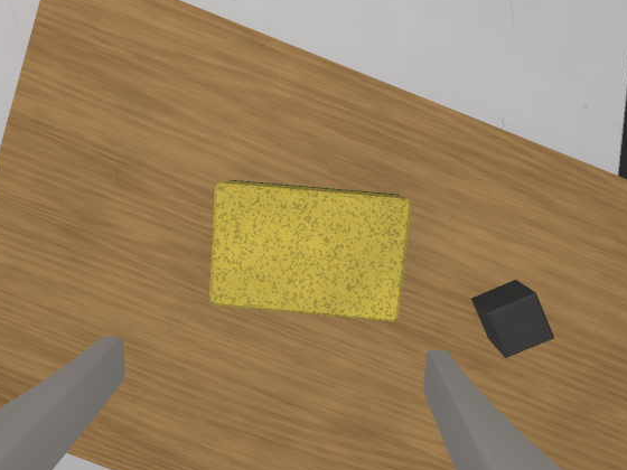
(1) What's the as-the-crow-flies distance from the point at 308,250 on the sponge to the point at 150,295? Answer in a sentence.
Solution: Between the point at 308,250 on the sponge and the point at 150,295, the distance is 117 millimetres.
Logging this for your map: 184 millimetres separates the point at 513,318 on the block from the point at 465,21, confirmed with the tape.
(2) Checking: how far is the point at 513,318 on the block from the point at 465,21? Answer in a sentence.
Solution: In the real scene, the point at 513,318 on the block and the point at 465,21 are separated by 184 millimetres, point to point.
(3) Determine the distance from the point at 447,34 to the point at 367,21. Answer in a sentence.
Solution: Measured point to point, the point at 447,34 and the point at 367,21 are 50 millimetres apart.
